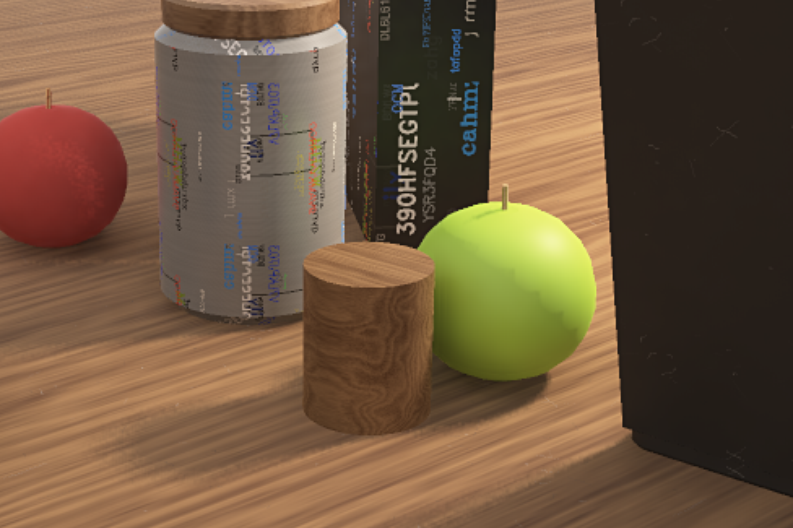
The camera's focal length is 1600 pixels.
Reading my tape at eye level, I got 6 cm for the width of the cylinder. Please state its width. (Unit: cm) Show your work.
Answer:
Physical size = 6.0 cm (as stated)
No estimate is needed, so the answer is 6.0 cm.
